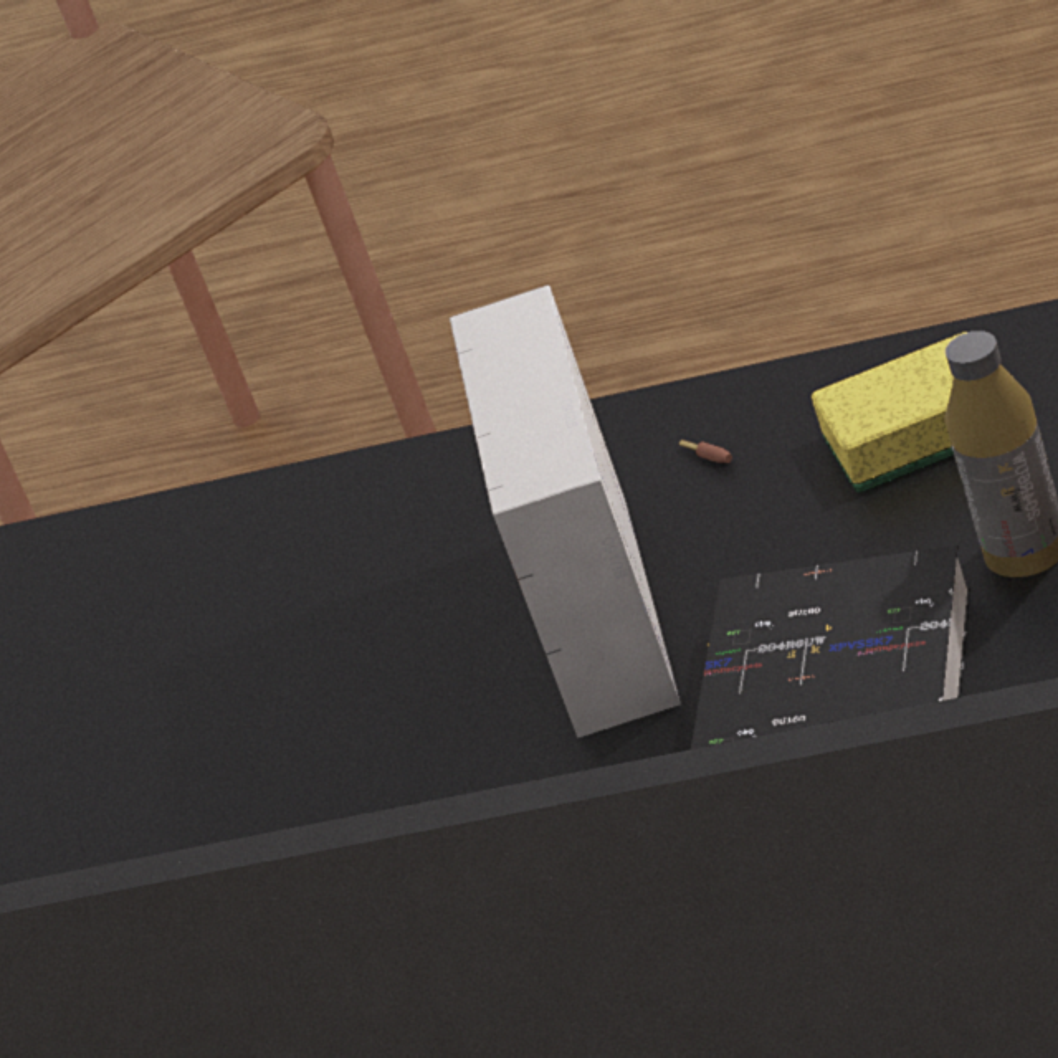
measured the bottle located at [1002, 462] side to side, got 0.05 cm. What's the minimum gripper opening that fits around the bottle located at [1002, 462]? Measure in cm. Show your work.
0.05 cm can't be right, so I'll go by the picture.
Depth ≈ 219.9 cm
Opposite edges: (957, 465), (1041, 441)
Size in pixels = sqrt((1041 - 957)^2 + (465 - 441)^2) = 87 px
Focal length ≈ 3800 px
Actual size = depth * size in pixels / focal length = 219.9 * 87 / 3800 = 5.0 cm
